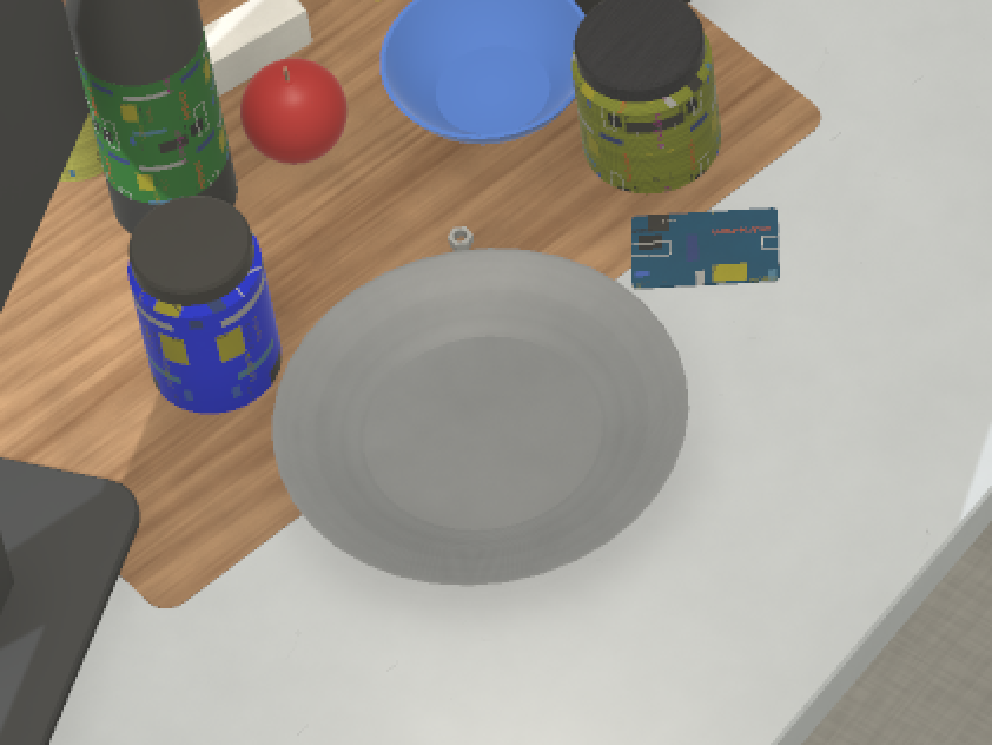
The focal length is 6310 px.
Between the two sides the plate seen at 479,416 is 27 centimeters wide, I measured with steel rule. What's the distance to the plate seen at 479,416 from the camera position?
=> 413 centimeters
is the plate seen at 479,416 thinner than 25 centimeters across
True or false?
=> false
